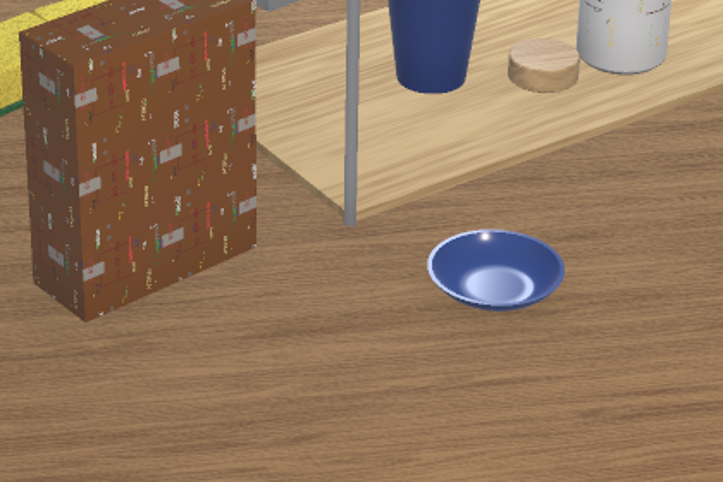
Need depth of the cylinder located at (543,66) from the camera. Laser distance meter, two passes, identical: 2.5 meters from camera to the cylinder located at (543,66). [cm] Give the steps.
Distance from the camera = 250.0 cm, as given
Answer: 250.0 cm
